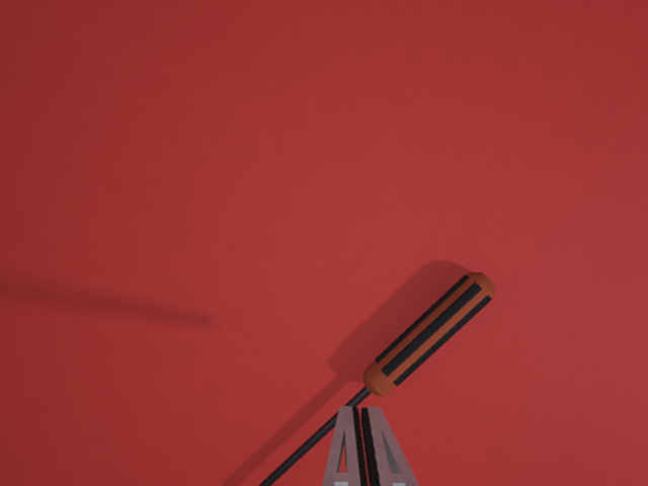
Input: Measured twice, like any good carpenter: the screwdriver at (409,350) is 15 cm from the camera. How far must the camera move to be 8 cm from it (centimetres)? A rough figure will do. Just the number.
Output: 7
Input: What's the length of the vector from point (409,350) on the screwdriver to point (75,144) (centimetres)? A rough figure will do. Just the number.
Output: 16
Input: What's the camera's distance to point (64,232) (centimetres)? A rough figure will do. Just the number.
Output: 17
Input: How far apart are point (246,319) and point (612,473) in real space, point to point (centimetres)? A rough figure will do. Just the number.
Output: 16
